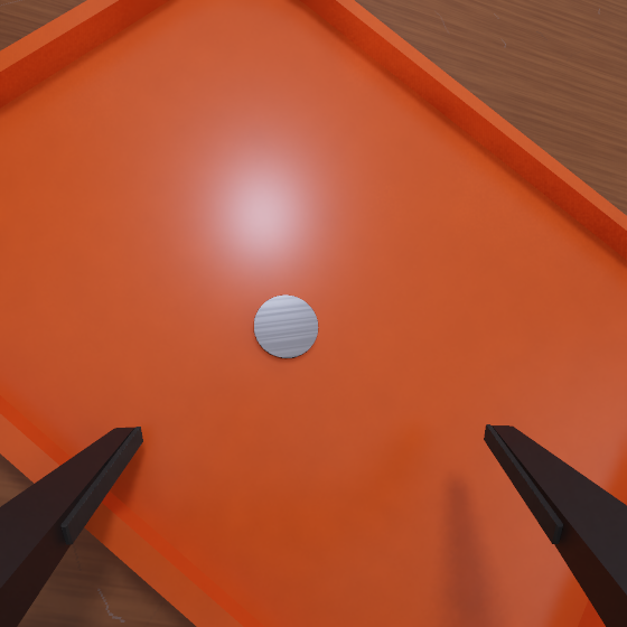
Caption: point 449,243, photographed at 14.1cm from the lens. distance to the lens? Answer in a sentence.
The range from the camera to point 449,243 is 14.1cm.
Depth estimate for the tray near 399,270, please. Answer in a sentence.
The camera sees the tray near 399,270 at a depth of 13.4cm.
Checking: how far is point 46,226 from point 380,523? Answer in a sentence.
Between point 46,226 and point 380,523, the distance is 13.3cm.
